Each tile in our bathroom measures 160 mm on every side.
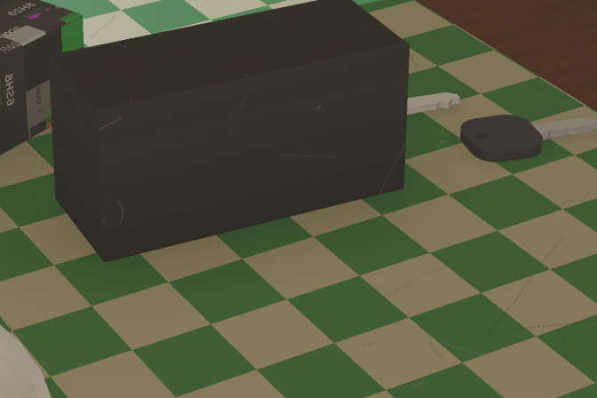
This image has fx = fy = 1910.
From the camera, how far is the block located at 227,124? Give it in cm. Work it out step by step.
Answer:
Real size ~ 11.2 cm
Edges: (53, 163), (407, 90)
Size in pixels = sqrt((407 - 53)**2 + (163 - 90)**2) = 361 px
Distance = focal length * real size / size in pixels = 1910 * 11.2 / 361 = 59.3 cm
